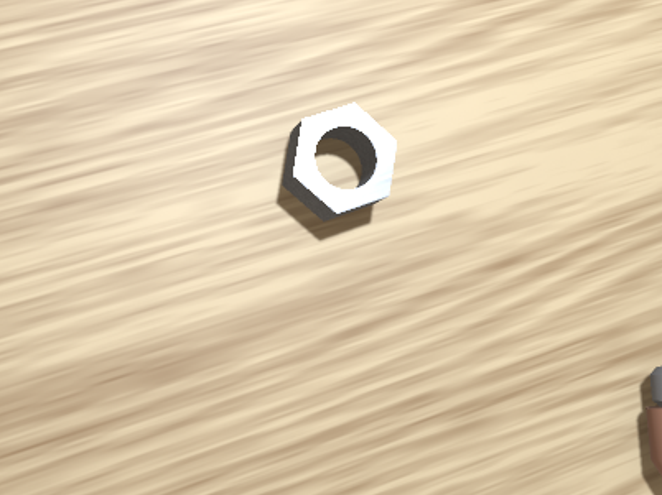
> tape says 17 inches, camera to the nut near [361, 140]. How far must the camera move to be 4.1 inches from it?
12.9 inches.
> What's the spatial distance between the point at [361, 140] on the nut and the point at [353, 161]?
Approximately 0.6 inches.
